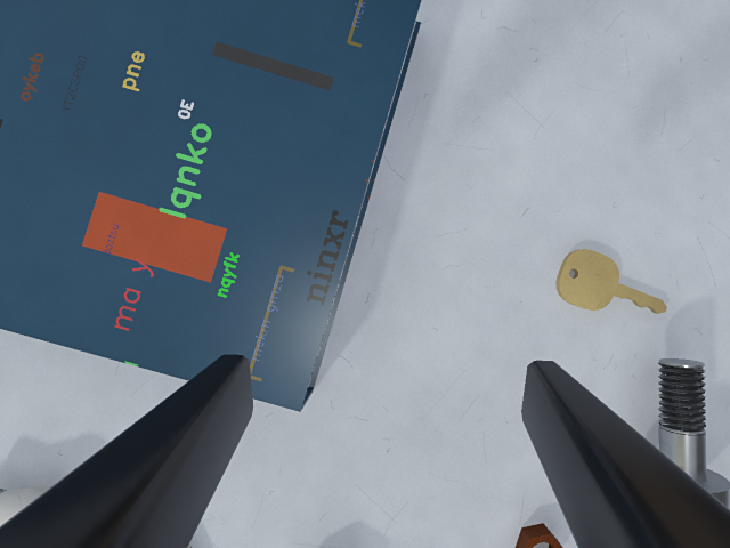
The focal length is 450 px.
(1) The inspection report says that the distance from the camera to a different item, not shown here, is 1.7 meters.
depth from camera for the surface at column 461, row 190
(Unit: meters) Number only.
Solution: 0.186
